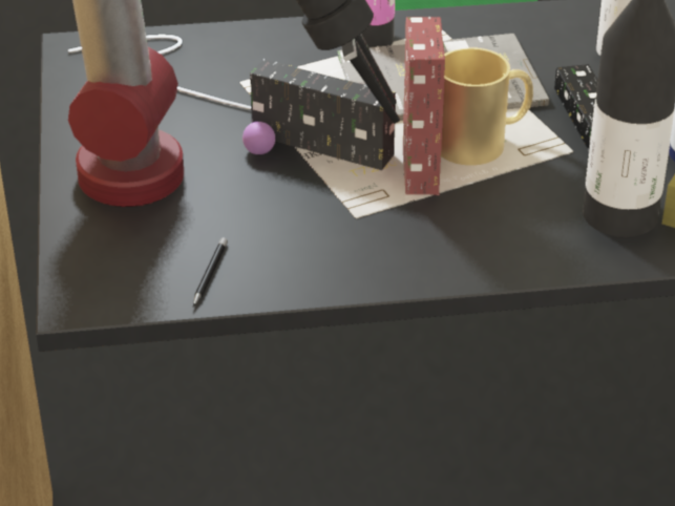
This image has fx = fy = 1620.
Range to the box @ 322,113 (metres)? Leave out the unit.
1.95

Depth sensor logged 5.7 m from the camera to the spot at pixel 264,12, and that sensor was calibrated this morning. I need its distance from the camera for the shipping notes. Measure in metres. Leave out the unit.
5.7

